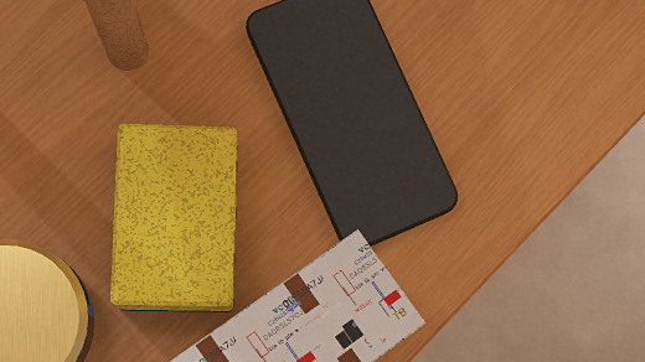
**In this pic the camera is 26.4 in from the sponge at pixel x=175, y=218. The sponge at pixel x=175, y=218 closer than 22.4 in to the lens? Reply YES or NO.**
NO

